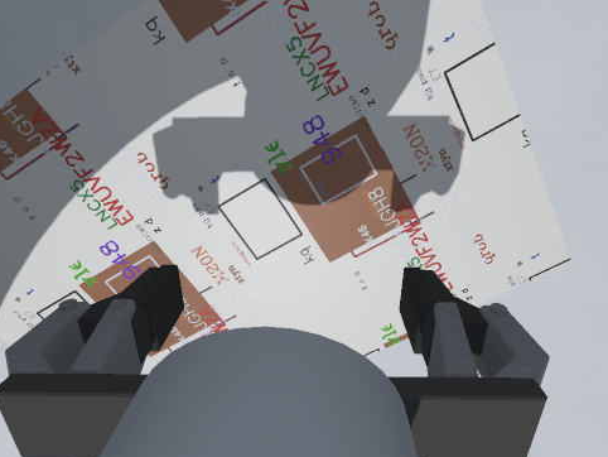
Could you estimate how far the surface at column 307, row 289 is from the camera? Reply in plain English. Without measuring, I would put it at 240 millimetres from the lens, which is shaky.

The depth is 190 millimetres.

